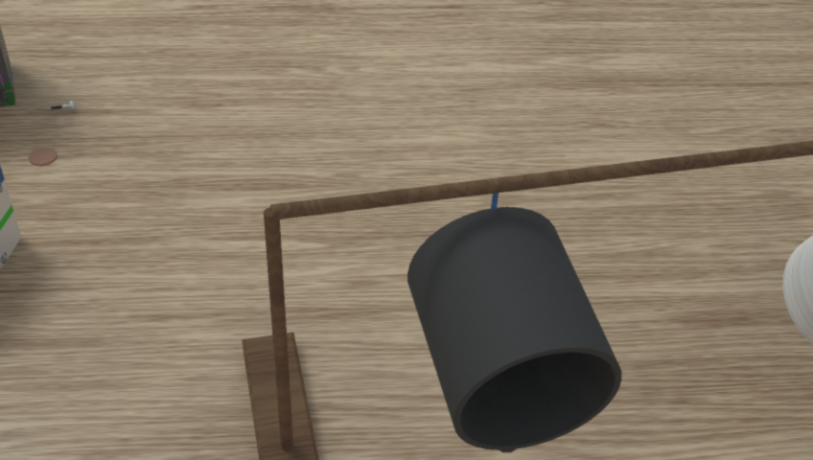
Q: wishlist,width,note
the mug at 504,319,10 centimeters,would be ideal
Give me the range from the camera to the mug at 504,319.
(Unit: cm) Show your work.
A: Real size ≈ 7.0 cm
Edge pixels: (430, 353), (587, 301)
Apparent size = √((587 - 430)² + (353 - 301)²) = 165 px
Focal length ≈ 1010 px
Distance from the camera = focal length × real size / apparent size = 1010 × 7.0 / 165 = 42.8 cm
